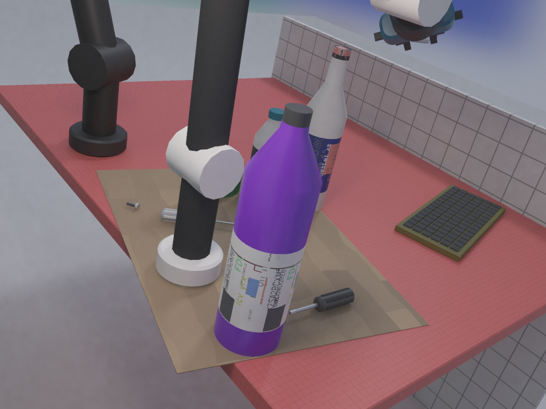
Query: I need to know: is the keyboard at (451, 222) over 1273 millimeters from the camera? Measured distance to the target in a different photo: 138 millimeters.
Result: no
